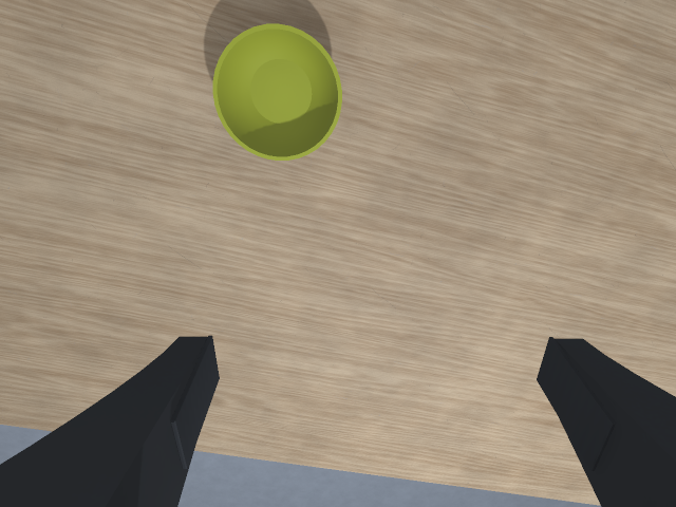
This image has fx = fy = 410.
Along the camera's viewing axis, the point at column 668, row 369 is 47.2 cm out.
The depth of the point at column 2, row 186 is 34.2 cm.
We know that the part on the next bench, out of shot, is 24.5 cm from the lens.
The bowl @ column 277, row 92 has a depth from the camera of 31.1 cm.
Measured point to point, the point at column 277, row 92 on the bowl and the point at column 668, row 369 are 52.7 cm apart.
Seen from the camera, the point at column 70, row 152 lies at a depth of 33.1 cm.
